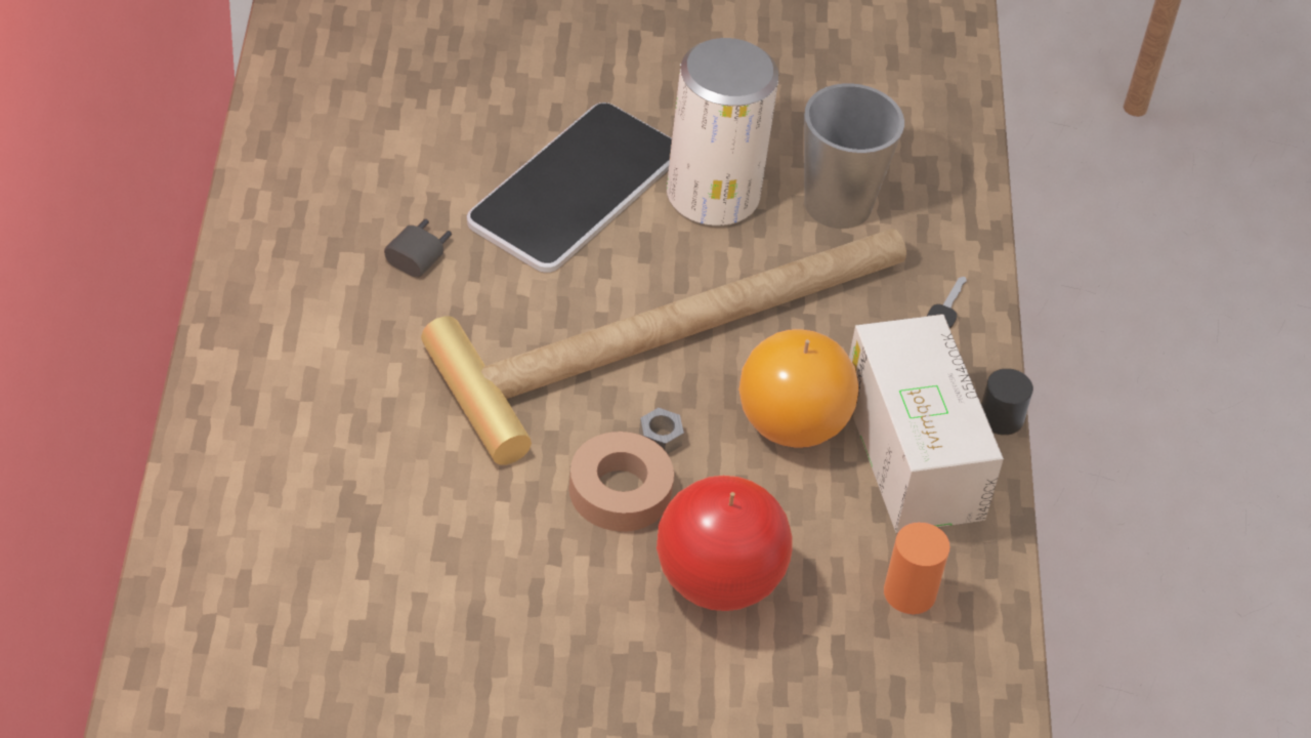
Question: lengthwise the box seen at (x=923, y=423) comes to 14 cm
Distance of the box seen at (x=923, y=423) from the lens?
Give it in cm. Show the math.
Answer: Real size = 14.0 cm (from the question)
Endpoints: (885, 322), (959, 523)
Size in pixels = √((959 - 885)² + (523 - 322)²) = 214 px
Focal length ≈ 2460 px
Depth = focal length × real size / size in pixels = 2460 × 14.0 / 214 = 160.9 cm
